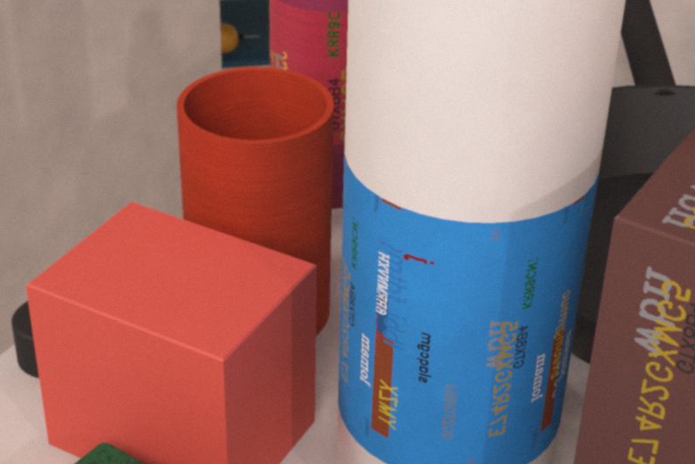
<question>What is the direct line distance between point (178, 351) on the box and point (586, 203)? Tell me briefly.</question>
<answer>Estimated: 15.6 cm.</answer>
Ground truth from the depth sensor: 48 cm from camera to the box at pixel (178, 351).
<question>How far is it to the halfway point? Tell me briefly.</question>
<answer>It works out to 24 cm.</answer>
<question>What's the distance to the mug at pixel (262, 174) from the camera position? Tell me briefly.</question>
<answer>54.9 cm from the camera.</answer>
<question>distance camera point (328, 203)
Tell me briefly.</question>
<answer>It's 58.5 cm away.</answer>
